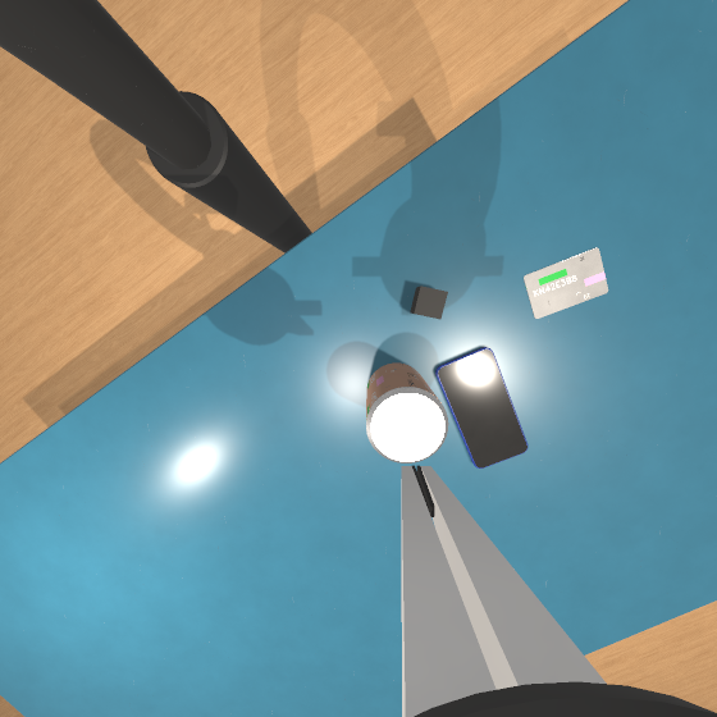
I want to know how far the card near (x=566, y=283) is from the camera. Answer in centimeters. 32
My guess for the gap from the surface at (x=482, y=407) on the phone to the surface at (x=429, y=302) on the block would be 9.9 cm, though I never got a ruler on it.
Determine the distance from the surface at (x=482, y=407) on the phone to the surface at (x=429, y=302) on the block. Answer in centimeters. 15.1
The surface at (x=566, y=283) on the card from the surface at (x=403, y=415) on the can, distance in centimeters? 25.6
